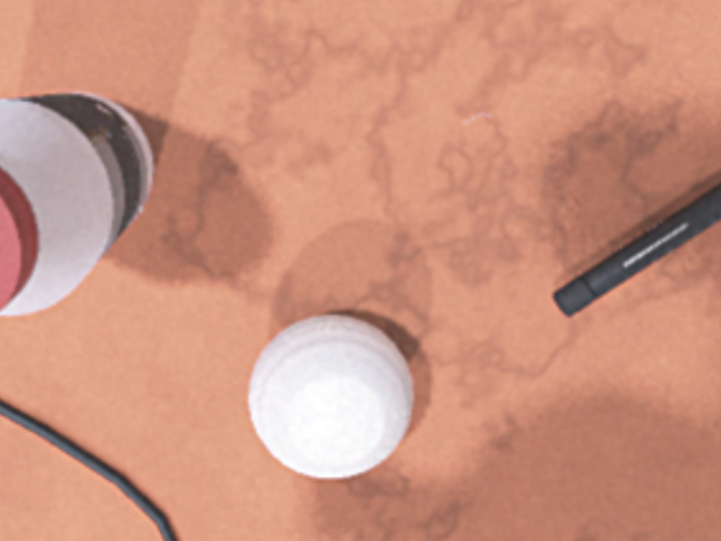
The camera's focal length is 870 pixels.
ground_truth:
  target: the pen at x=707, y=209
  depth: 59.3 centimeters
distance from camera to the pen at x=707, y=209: 59.3 centimeters
